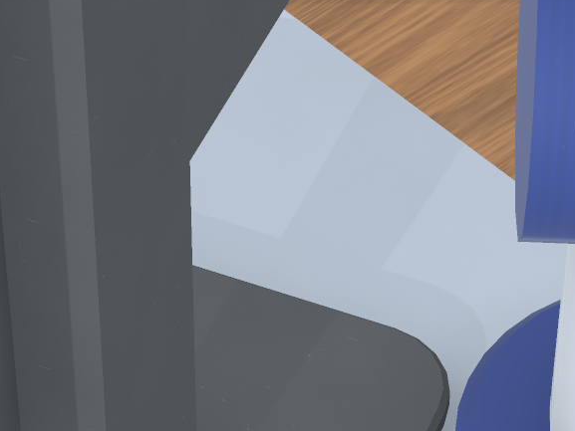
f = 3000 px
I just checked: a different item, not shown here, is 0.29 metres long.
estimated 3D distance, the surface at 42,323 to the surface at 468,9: 1.64 metres
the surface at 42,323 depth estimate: 0.75 metres
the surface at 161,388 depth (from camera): 0.8 metres
